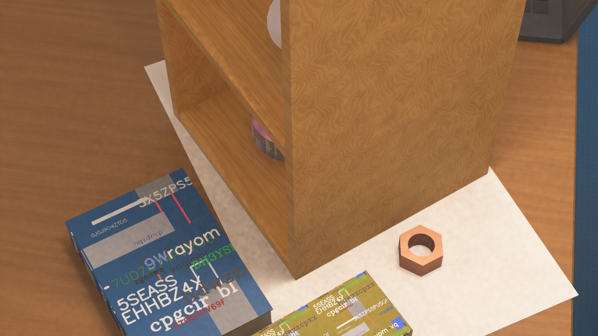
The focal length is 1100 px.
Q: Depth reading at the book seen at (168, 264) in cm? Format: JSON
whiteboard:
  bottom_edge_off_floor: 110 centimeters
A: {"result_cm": 98.4}
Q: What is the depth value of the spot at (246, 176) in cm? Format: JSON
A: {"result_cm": 106.5}
